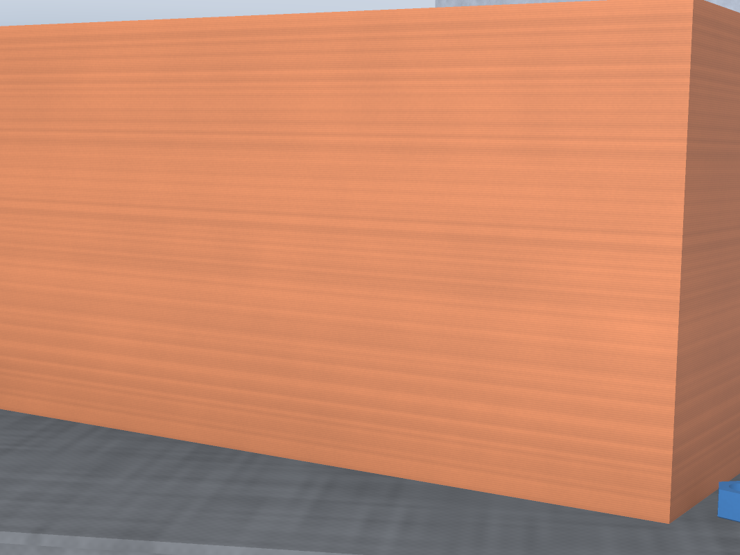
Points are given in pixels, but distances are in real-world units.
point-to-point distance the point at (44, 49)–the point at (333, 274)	121 millimetres.
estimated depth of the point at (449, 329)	332 millimetres.
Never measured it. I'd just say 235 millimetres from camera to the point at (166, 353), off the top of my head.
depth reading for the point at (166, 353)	380 millimetres.
